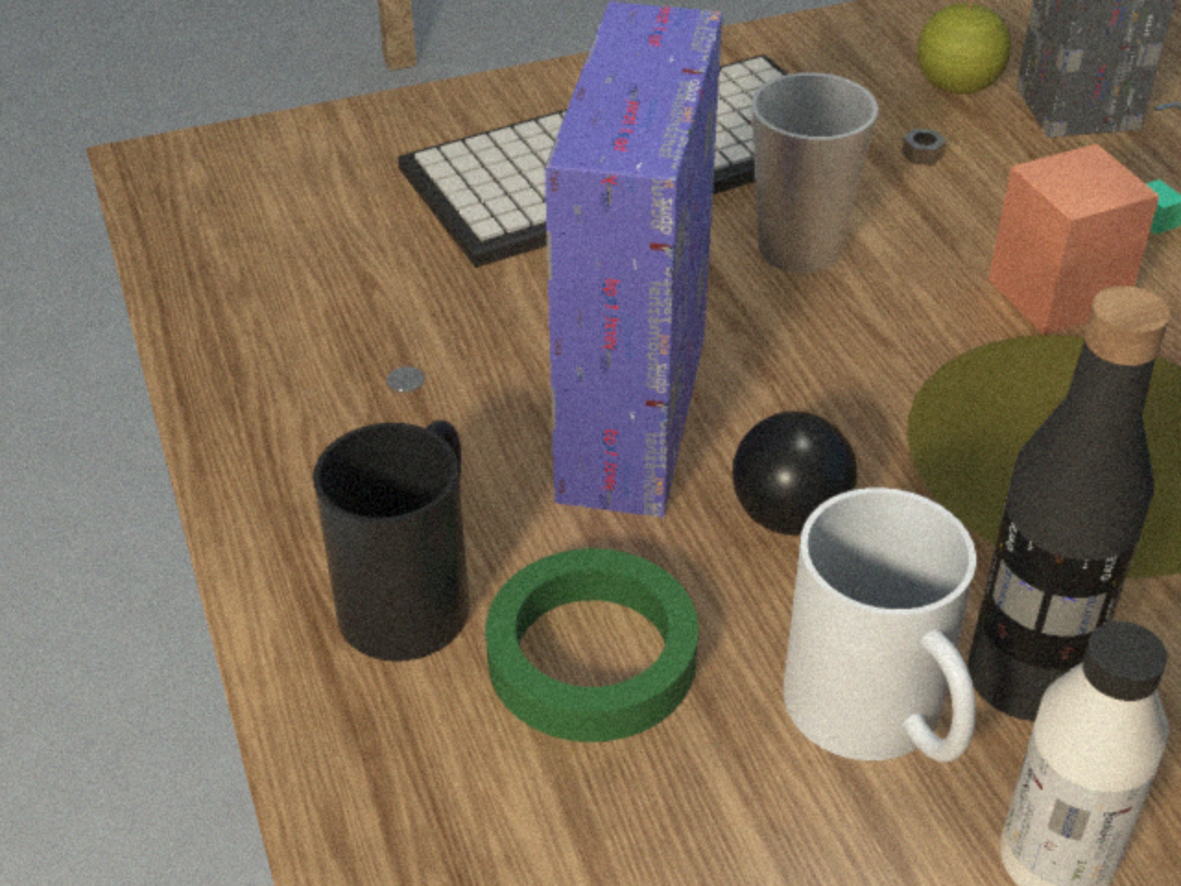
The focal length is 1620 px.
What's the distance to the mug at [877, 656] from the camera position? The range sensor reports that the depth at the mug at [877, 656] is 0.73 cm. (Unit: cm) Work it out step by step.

0.73 cm can't be right, so I'll go by the picture.
Actual span ≈ 7.6 cm
Edges: (792, 622), (960, 625)
Apparent span = sqrt((960 - 792)^2 + (625 - 622)^2) = 168 px
Depth = focal length * actual span / apparent span = 1620 * 7.6 / 168 = 73.3 cm
